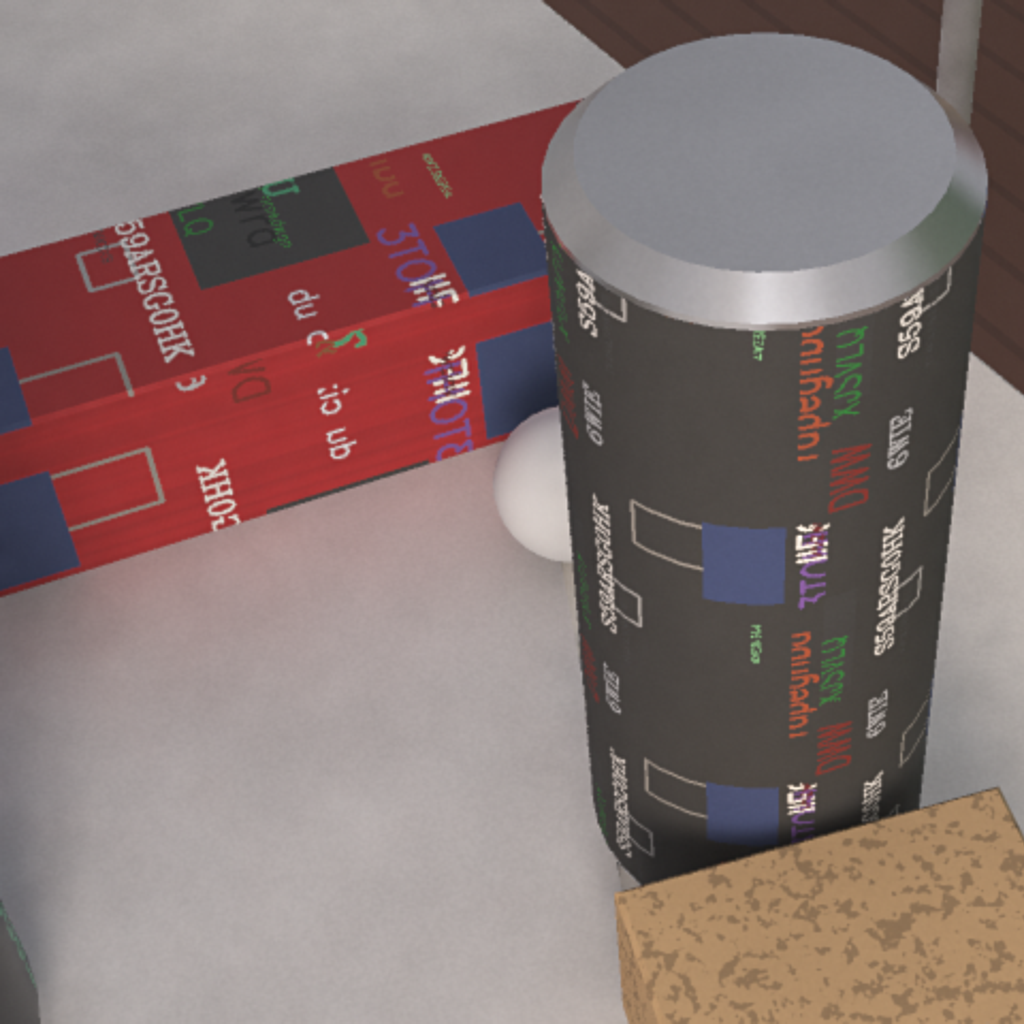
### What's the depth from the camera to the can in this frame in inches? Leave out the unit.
9.8

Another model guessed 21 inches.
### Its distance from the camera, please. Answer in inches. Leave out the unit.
9.8

